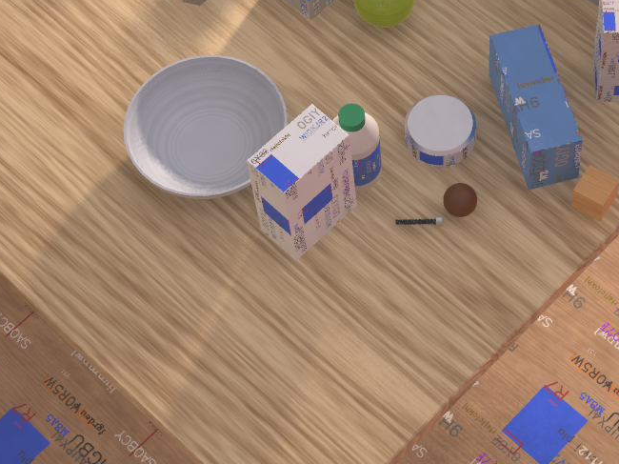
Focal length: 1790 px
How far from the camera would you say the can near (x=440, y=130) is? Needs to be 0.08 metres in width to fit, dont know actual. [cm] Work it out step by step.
Actual size ≈ 8.3 cm
Opposite edges: (405, 130), (475, 130)
Size in pixels = 475 - 405 = 70 px
Distance from the camera = focal length · actual size / size in pixels = 1790 · 8.3 / 70 = 212.2 cm
